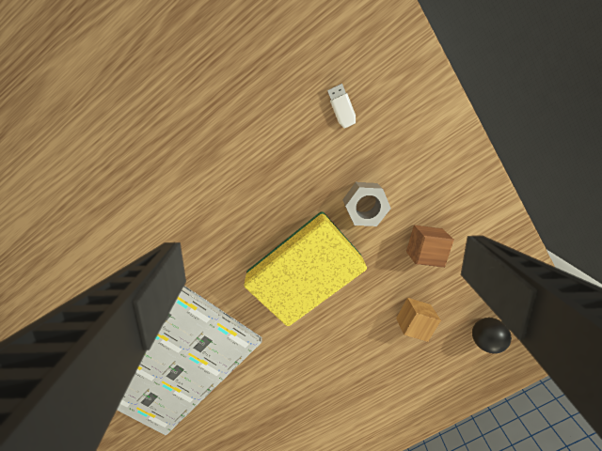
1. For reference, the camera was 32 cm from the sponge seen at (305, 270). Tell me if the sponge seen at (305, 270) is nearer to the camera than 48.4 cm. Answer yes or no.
yes
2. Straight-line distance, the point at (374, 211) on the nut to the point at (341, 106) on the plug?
about 9.7 cm
